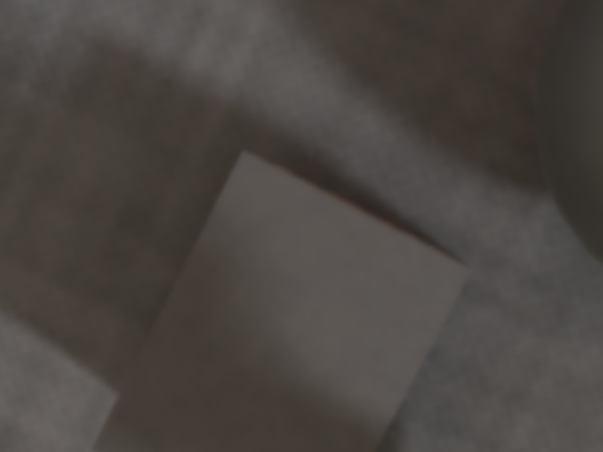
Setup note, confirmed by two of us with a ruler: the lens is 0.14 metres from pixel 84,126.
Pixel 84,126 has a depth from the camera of 0.14 metres.
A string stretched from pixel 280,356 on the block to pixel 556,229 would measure 0.04 metres.
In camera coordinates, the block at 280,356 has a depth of 0.11 metres.
